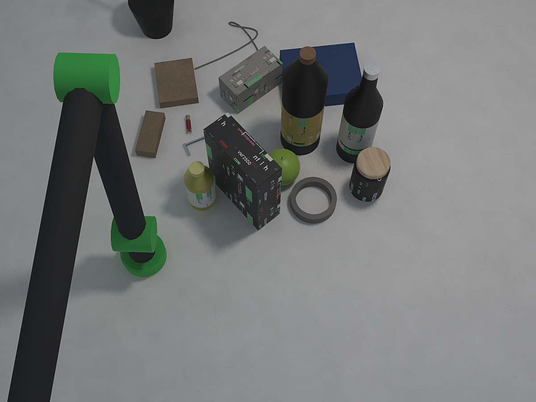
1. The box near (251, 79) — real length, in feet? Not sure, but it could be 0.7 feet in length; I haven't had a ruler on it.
0.5 feet
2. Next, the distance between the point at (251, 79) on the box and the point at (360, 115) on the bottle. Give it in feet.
1 foot
